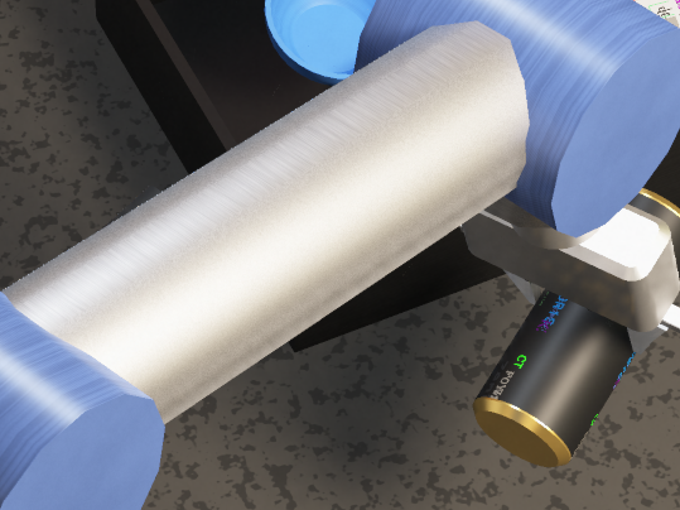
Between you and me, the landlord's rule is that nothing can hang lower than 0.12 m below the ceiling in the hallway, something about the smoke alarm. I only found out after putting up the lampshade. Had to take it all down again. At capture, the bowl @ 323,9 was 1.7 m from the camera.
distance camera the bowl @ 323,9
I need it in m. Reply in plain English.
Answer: The camera is separated from the bowl @ 323,9 by 1.7 m.
